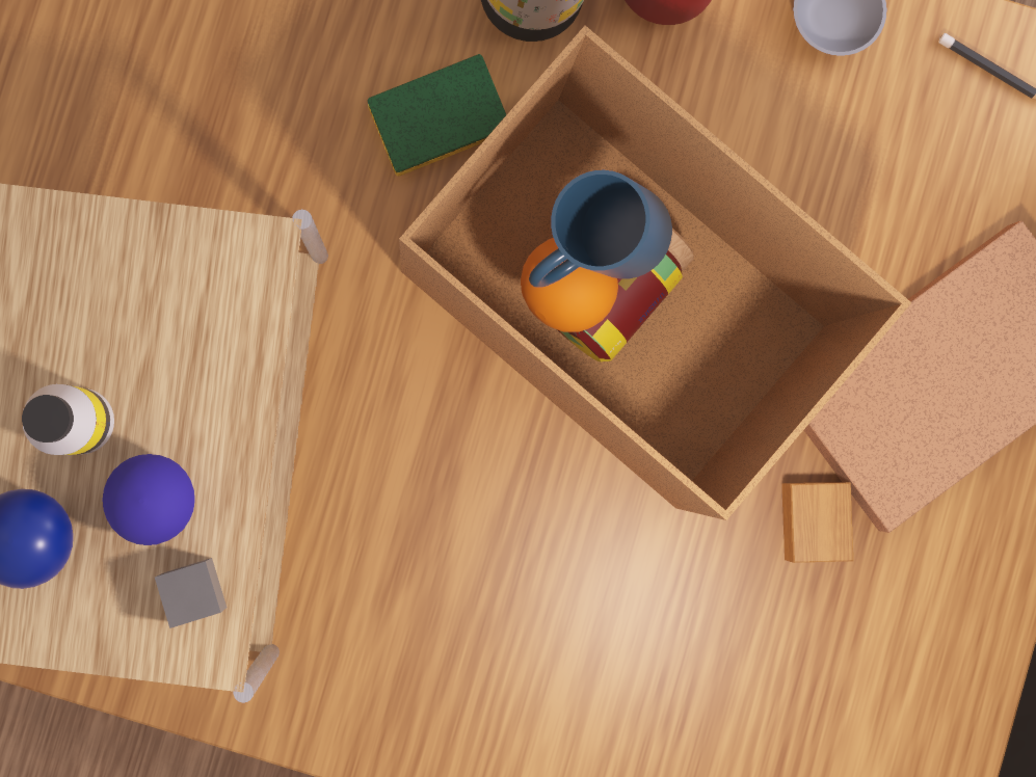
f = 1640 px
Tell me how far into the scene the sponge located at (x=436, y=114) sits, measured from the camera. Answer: ~134.8 centimeters
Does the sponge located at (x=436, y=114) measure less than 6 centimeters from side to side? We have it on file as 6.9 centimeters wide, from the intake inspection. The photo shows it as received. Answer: no
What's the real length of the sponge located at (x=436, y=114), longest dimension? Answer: ~10.3 centimeters
